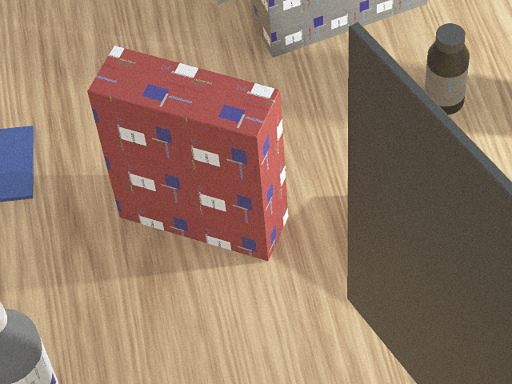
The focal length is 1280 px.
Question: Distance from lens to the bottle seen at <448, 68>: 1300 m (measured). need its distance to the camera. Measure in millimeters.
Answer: I think there's been a mix-up: it looks like 1321 mm, not 1300 m.

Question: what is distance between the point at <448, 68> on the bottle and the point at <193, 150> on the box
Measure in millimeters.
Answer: 305 mm.

